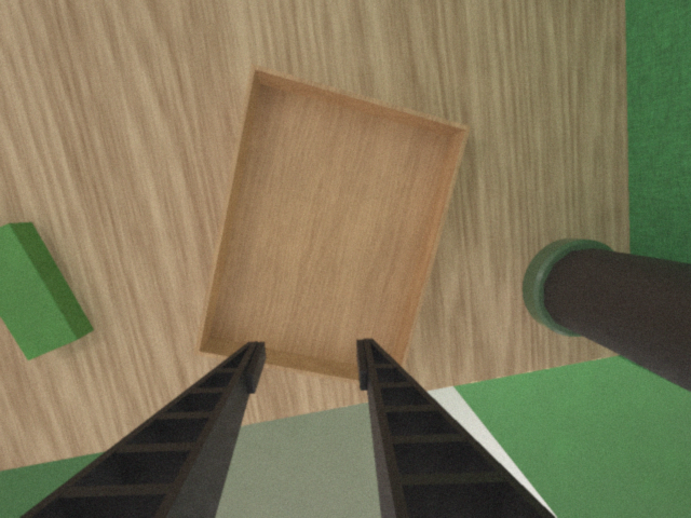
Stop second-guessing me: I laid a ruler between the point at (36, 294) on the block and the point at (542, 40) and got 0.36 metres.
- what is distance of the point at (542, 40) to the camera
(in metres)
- Roughly 0.24 metres
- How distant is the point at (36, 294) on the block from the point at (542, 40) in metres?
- 0.36 metres
